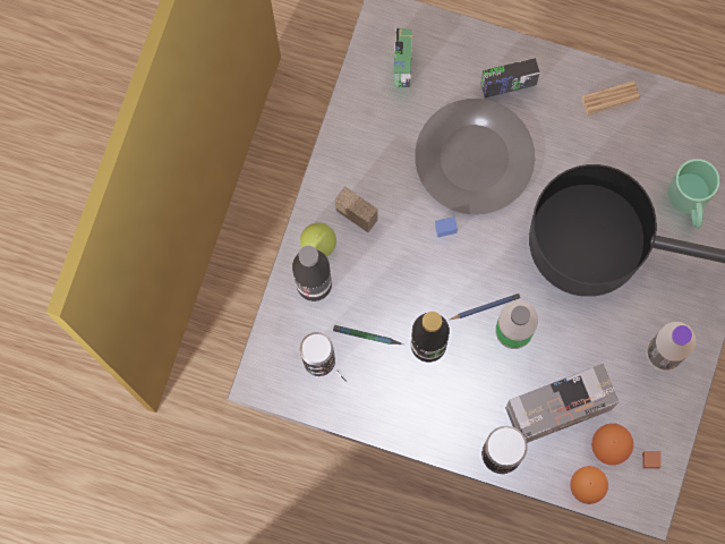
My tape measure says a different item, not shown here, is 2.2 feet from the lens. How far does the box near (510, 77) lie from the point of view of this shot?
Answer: about 9.9 feet
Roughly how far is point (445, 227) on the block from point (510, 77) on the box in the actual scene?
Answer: about 0.9 feet
